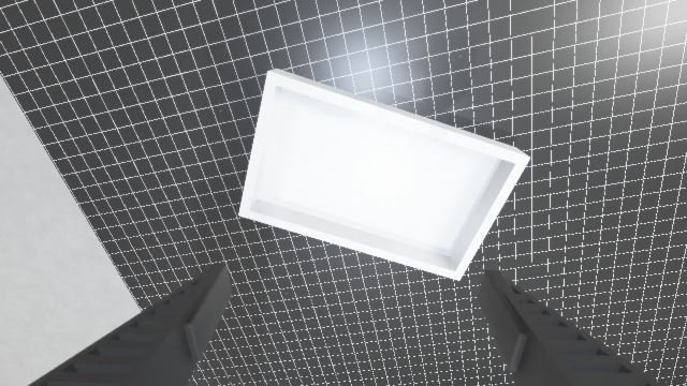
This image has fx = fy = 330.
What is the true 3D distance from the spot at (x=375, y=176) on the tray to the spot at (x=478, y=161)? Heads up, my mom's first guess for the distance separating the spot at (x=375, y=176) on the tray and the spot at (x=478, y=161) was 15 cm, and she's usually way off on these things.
roughly 7.5 cm
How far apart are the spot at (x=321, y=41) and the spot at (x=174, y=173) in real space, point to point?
roughly 15.1 cm
